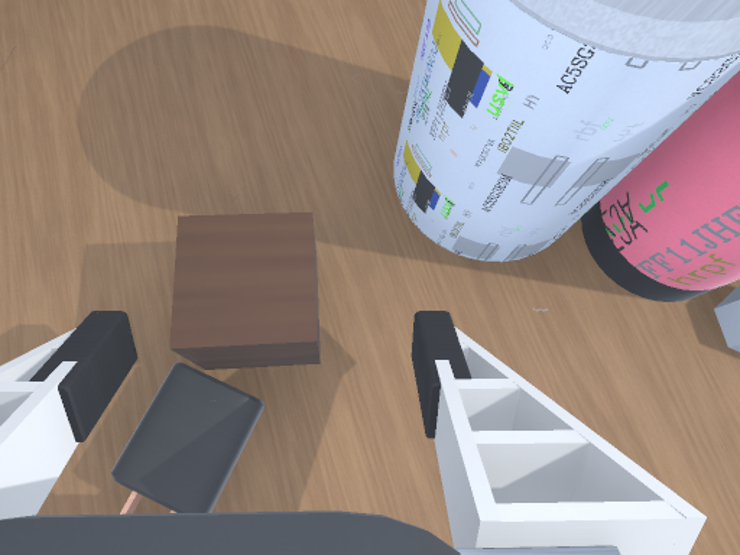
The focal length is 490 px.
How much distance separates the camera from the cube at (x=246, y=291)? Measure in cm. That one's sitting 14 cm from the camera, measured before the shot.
14
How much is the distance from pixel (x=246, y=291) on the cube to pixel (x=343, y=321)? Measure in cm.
4.9
